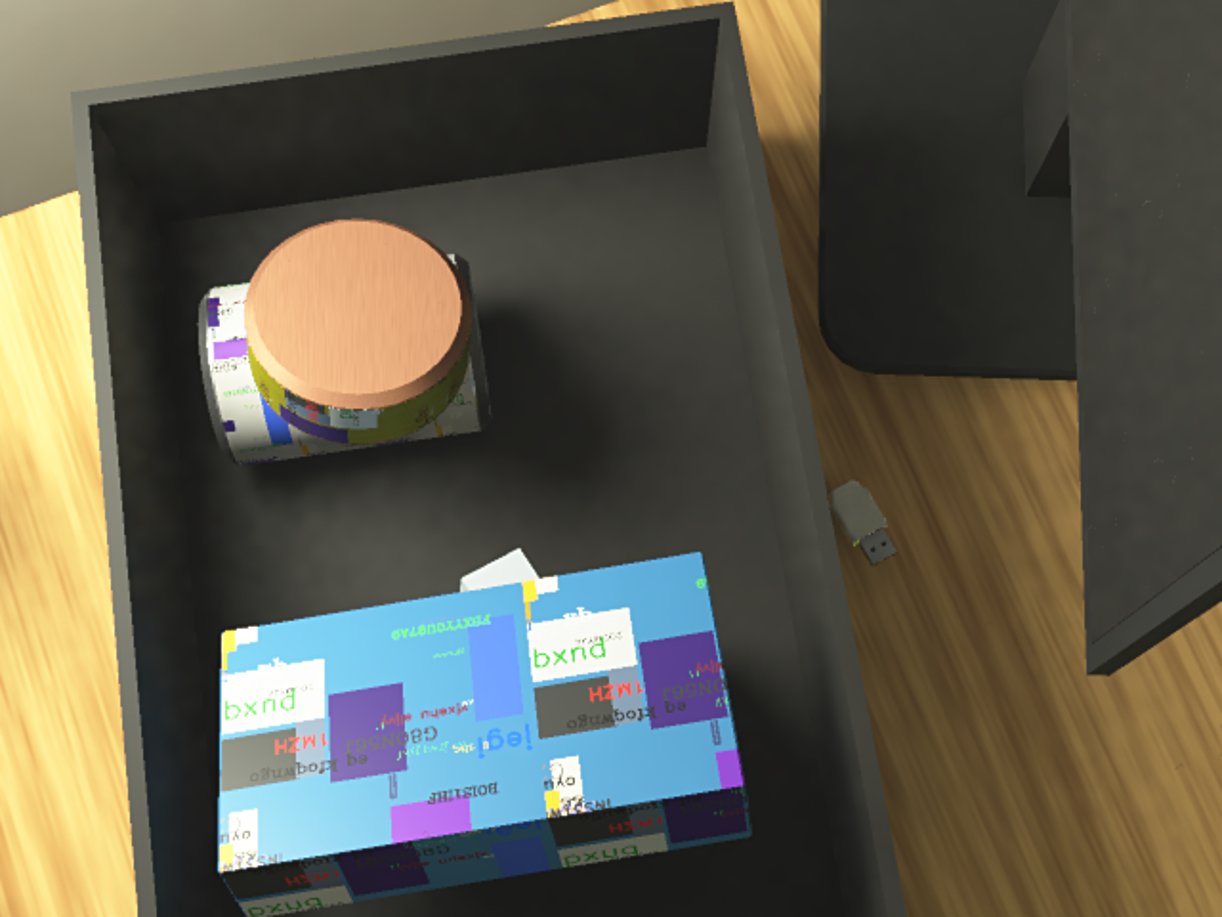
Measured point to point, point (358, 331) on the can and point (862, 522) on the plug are 0.234 meters apart.
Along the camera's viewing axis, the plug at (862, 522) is 0.807 meters out.
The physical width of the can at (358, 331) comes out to 0.082 meters.
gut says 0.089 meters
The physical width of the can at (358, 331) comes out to 0.082 meters.
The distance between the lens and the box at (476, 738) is 0.656 meters.
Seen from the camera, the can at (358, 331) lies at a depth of 0.711 meters.
